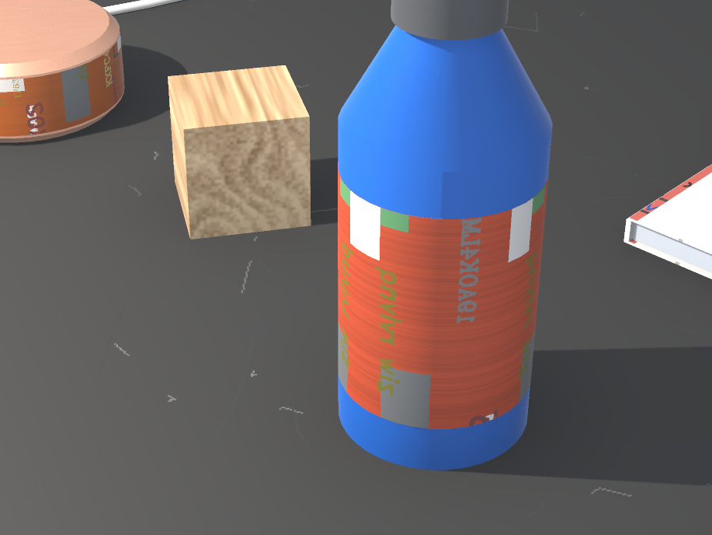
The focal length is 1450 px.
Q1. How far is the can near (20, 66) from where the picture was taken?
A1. 57 cm.

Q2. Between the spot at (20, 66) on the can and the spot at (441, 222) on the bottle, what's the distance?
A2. 25.9 cm.

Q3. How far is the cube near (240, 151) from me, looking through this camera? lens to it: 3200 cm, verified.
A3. About 51 cm, going by the photo. Is 3200 cm a typo?

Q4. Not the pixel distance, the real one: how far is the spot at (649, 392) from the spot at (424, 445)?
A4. 8.1 cm.

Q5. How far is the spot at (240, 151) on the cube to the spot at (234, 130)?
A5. 0.9 cm.

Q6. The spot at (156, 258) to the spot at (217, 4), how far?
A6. 23.8 cm.

